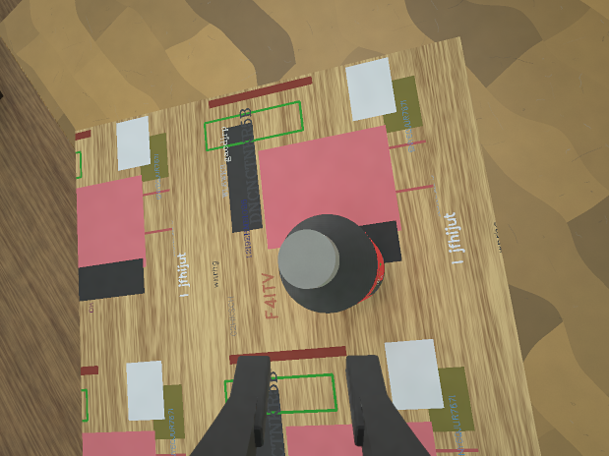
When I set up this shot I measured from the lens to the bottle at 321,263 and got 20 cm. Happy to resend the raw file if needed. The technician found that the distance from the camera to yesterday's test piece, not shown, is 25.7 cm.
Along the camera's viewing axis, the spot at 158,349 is 40.7 cm out.
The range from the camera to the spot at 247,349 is 38.4 cm.
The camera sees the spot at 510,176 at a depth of 34.6 cm.
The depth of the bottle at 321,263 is 20 cm.
